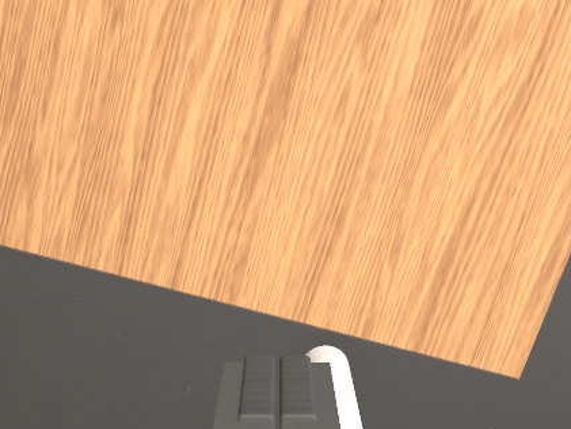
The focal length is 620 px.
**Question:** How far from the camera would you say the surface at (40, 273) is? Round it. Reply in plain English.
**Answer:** The depth is 1.11 meters.

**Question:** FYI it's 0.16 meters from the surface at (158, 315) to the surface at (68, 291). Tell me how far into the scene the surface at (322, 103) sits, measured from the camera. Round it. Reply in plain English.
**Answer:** That's 0.39 meters.

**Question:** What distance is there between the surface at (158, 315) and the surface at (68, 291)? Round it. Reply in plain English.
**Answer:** 0.16 meters, as you mentioned.

